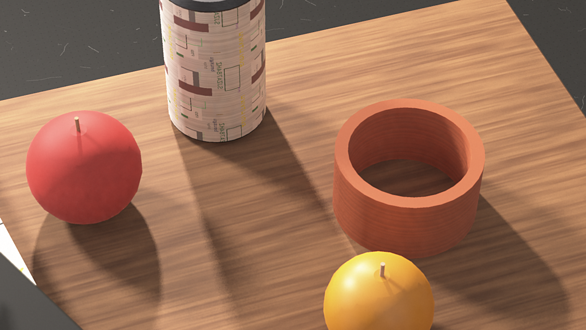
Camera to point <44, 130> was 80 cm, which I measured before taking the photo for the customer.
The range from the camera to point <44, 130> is 80 cm.
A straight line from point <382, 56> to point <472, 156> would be 16 cm long.
